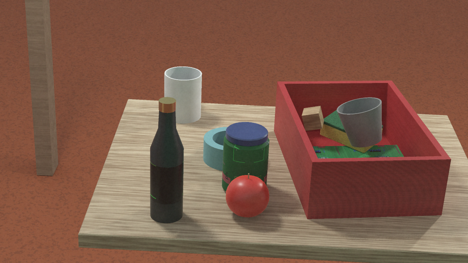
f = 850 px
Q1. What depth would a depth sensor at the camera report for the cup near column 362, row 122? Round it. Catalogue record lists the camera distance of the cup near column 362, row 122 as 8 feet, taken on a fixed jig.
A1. 8 feet

